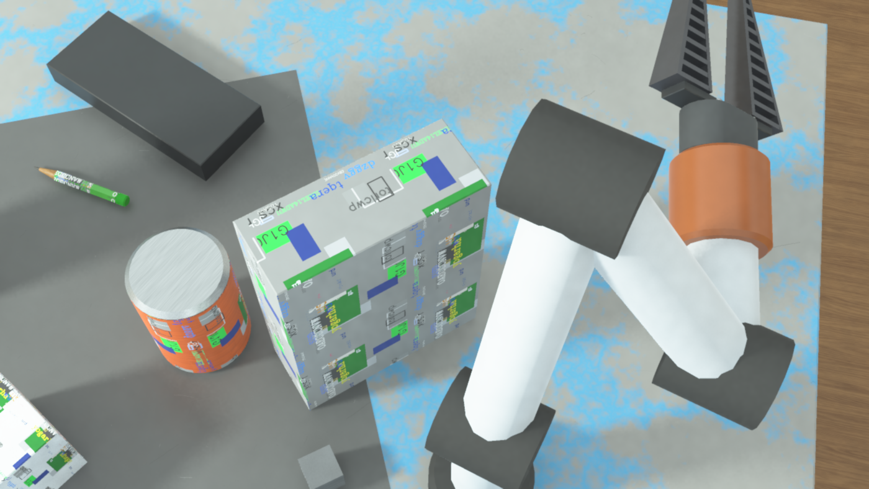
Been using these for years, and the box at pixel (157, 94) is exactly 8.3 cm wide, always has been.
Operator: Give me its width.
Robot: 8.3 cm
